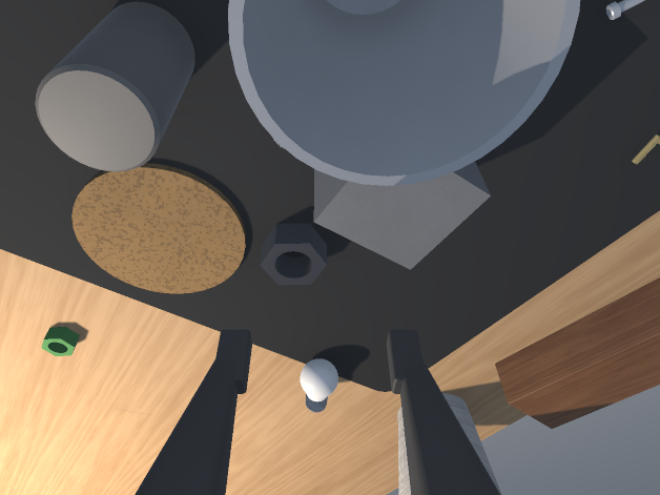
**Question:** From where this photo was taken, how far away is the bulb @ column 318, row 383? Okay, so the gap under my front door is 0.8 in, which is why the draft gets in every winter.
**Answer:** Approx. 13.1 in.

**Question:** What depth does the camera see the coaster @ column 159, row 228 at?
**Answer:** Approx. 10.2 in.

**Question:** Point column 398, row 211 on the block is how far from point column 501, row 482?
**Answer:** Approx. 101.4 in.

